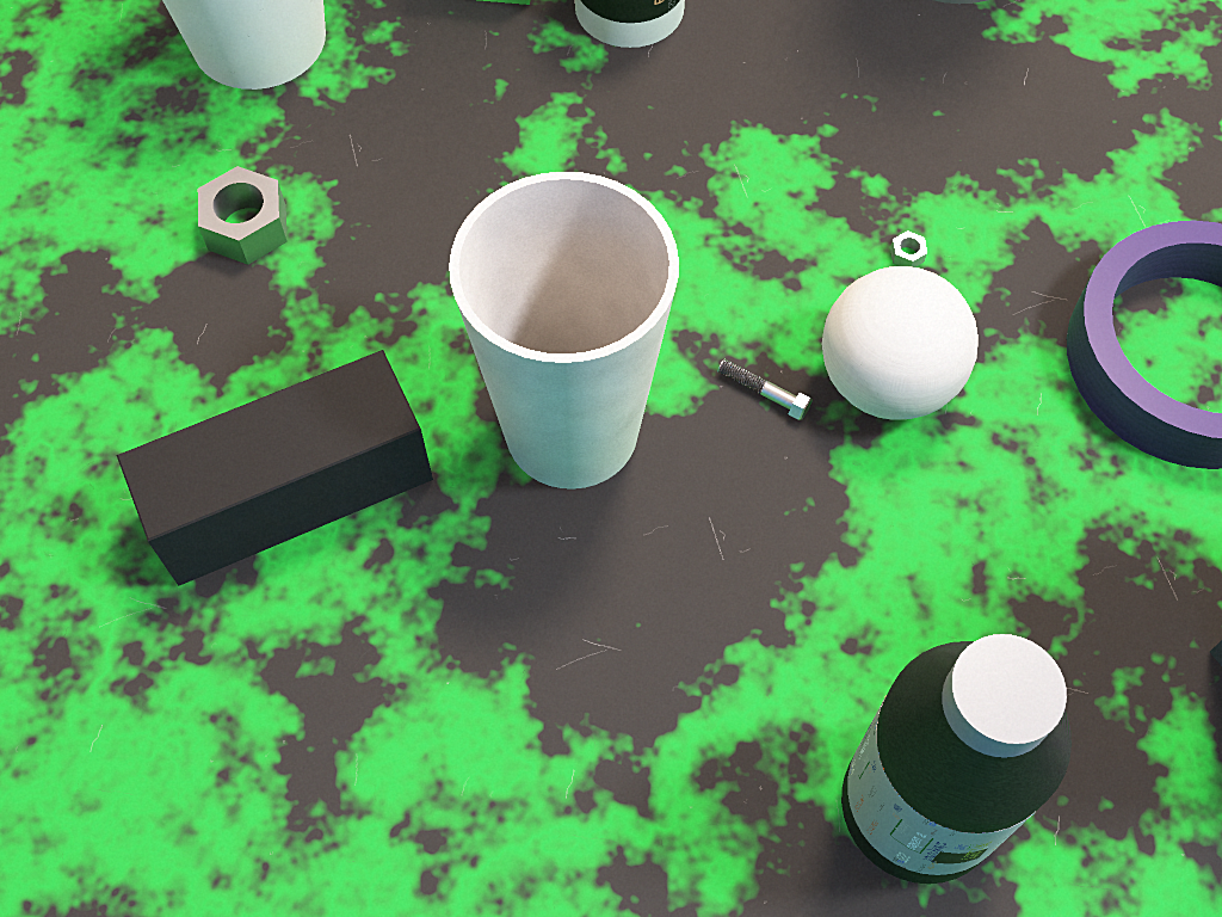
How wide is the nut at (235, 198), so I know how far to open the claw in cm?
Around 3.5 cm across.

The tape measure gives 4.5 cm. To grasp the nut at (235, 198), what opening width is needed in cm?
The stated value is 4.5 cm.

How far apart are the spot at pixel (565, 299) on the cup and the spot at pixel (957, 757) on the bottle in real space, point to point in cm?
Straight line: 28 cm.

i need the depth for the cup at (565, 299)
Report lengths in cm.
That's 67.3 cm.

